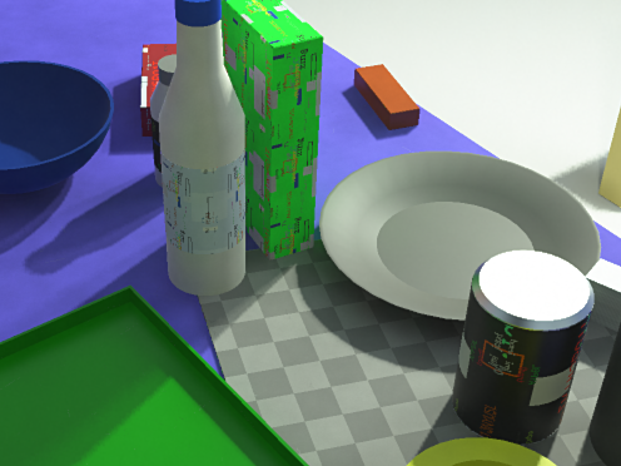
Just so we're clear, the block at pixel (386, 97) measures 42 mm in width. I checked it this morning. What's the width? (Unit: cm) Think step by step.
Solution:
True span = 4.2 cm (from the question)
Answer: 4.2 cm
